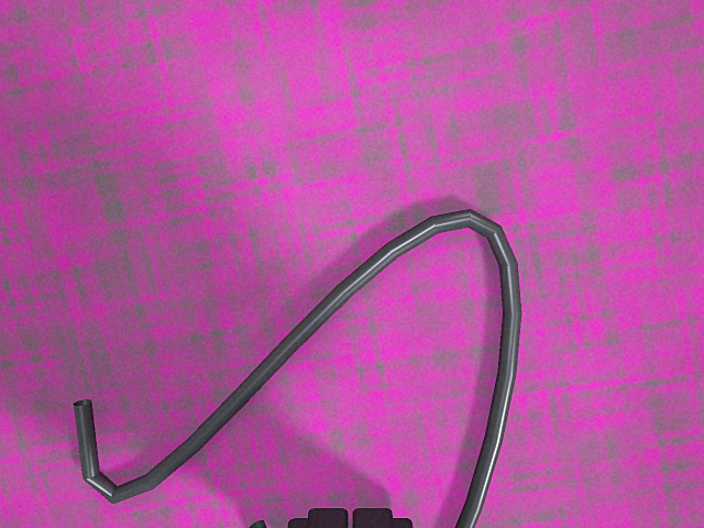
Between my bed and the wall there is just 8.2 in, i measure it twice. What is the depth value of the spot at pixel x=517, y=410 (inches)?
~5.1 in
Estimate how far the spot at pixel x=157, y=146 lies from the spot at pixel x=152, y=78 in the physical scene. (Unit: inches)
~0.6 in
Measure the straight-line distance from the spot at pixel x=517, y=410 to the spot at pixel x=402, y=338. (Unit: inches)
~1.2 in
